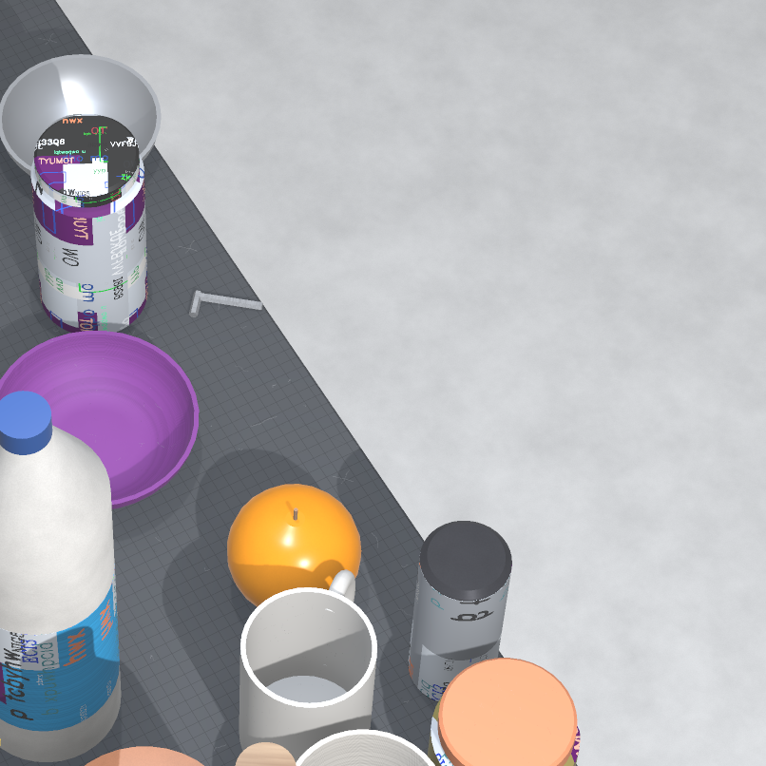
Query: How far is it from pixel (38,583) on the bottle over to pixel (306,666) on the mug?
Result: approx. 0.25m
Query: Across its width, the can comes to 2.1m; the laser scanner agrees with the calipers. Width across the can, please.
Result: That 2.1m doesn't fit this picture. I'd estimate 0.05m.
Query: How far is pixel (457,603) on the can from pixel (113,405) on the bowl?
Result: approx. 0.32m
